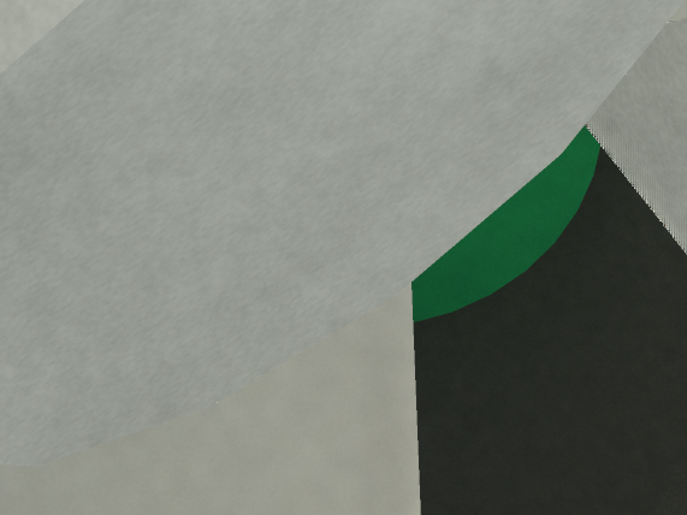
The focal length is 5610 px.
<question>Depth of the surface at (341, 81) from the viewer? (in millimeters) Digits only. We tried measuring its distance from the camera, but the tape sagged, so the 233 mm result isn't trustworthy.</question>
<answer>469</answer>
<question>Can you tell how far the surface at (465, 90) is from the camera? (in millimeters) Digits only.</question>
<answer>485</answer>
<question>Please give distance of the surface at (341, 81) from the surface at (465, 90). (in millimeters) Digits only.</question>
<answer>20</answer>
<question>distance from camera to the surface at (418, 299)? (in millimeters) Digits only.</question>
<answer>880</answer>
